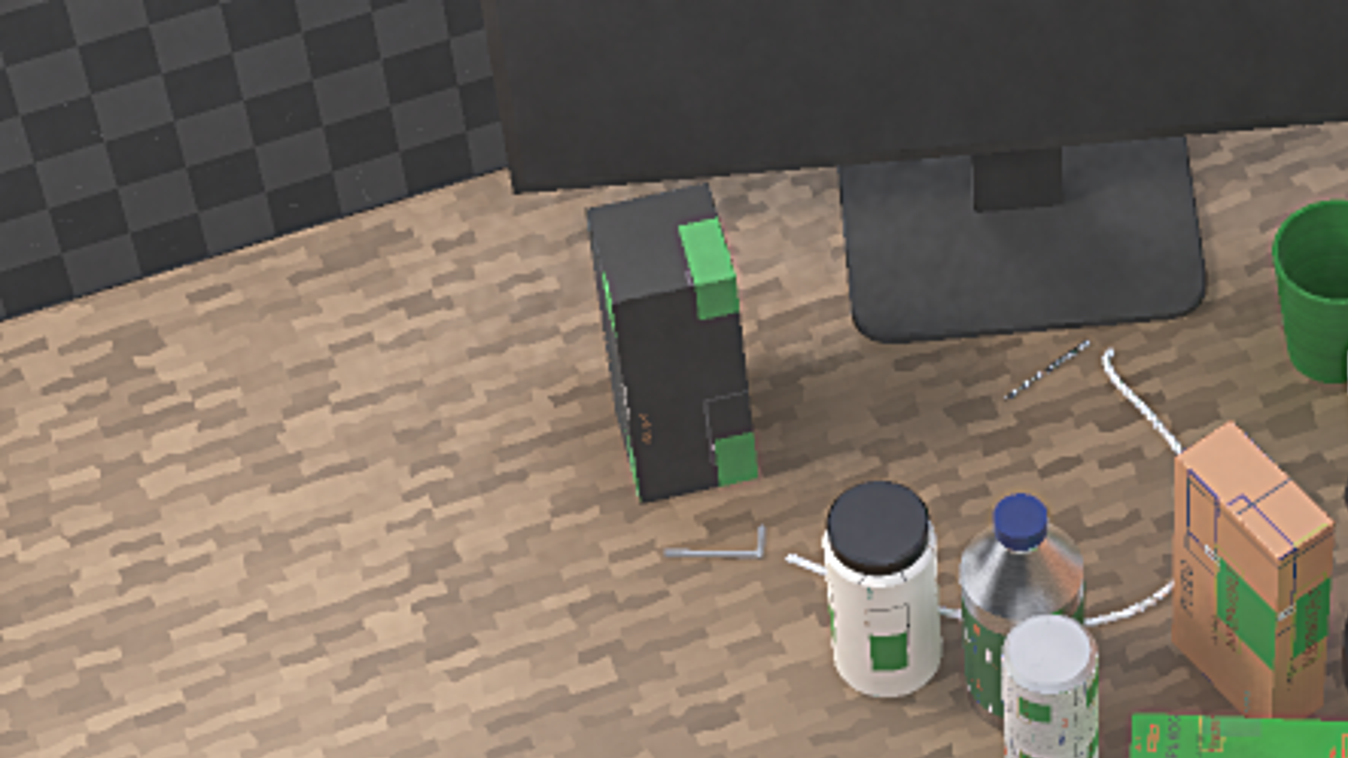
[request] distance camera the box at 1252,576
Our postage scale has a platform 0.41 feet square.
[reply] Roughly 8.5 feet.
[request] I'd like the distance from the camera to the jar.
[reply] I'd say 8.6 feet.
